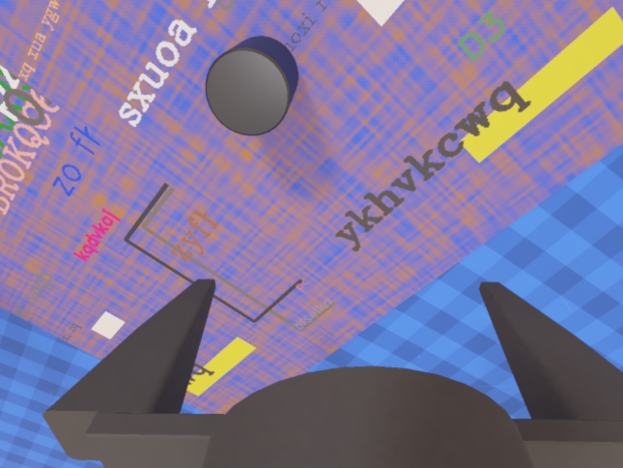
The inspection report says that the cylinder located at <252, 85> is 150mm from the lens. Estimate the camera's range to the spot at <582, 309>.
250mm
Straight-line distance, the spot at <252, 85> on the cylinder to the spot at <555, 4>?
130mm
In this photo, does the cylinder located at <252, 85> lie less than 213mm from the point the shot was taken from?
Yes
